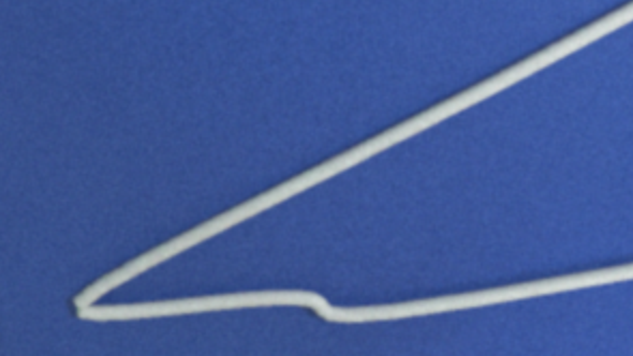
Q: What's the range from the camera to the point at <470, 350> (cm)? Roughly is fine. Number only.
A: 26
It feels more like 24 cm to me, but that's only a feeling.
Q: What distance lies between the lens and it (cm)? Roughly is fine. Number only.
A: 26
